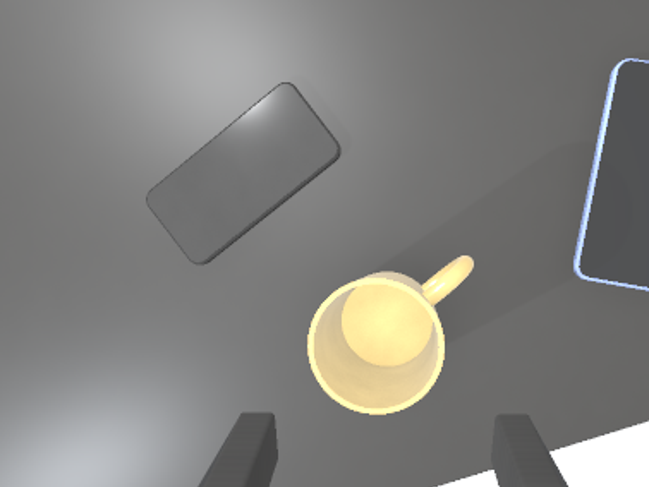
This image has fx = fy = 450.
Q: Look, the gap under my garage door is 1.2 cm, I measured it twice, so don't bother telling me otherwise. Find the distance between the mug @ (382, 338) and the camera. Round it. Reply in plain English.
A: Somewhere near 33 cm.
